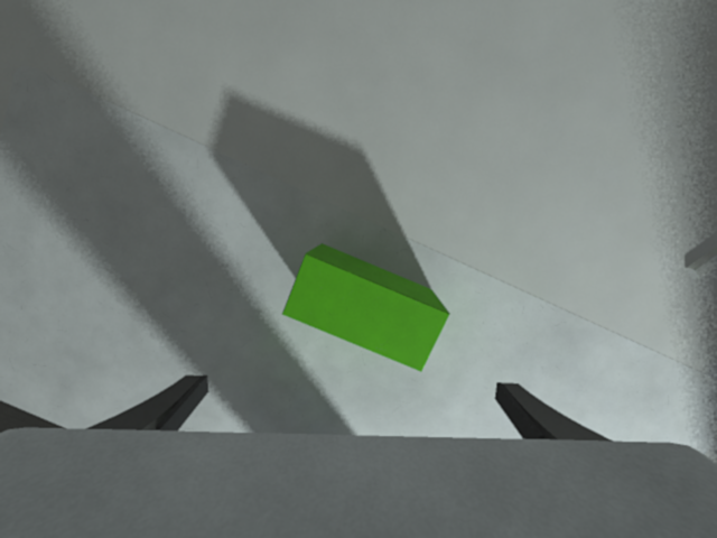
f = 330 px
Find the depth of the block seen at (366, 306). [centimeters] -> About 21.9 cm
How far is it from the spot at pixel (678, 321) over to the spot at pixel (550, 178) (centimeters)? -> About 17 cm
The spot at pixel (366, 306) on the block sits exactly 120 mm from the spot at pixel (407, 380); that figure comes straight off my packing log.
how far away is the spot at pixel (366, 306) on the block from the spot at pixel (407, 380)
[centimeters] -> 12 cm
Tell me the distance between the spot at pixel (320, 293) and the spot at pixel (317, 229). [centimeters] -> About 8.1 cm
